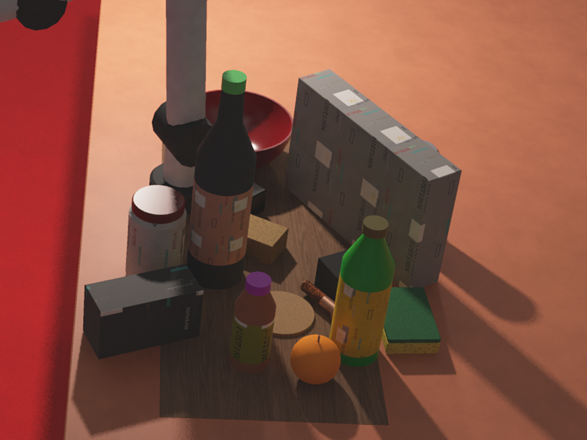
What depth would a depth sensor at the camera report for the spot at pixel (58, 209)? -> 10.3 ft
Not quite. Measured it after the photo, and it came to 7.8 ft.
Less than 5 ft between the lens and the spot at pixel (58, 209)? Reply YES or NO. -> NO
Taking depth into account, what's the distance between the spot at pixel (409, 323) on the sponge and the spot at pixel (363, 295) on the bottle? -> 0.3 ft
